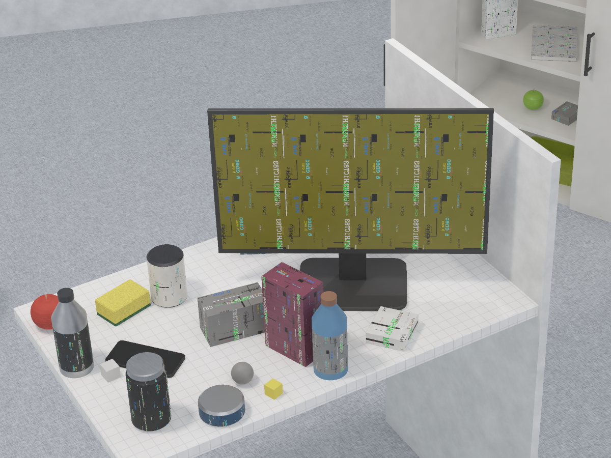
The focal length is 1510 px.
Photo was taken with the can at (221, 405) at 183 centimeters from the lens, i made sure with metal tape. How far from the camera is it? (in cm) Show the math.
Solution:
Depth ~ 183.0 cm (as stated)
So the depth is 183.0 cm.
